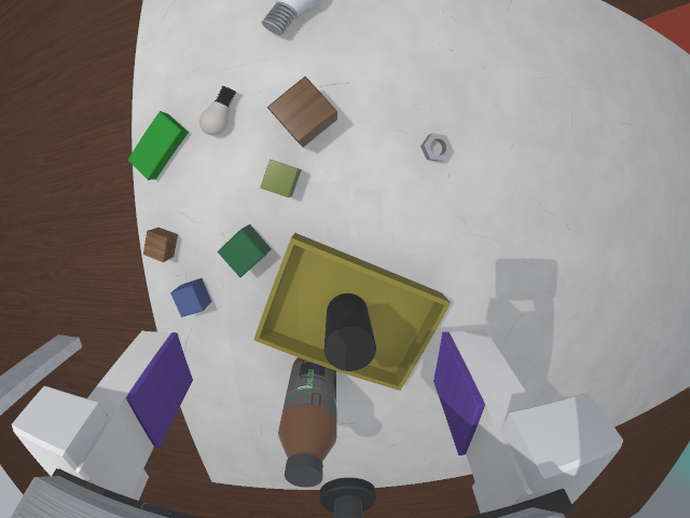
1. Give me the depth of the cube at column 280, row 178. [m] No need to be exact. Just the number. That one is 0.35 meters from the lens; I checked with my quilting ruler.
0.35
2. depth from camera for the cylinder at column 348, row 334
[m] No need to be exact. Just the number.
0.32
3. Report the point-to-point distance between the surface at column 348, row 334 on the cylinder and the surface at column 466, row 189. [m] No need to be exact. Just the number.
0.24
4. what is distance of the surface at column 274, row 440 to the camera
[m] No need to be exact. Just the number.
0.49
